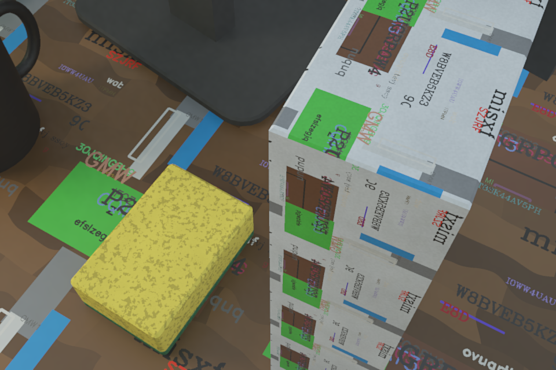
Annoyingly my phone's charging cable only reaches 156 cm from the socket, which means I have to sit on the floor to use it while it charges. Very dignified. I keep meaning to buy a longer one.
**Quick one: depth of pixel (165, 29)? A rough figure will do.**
56 cm.

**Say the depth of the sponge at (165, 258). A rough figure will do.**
42 cm.

